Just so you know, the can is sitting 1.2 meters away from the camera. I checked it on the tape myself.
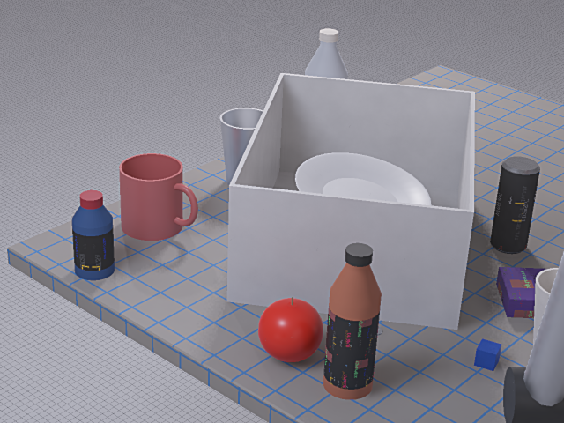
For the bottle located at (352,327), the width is 0.04 meters.
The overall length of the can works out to 0.11 meters.
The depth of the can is 1.2 meters.
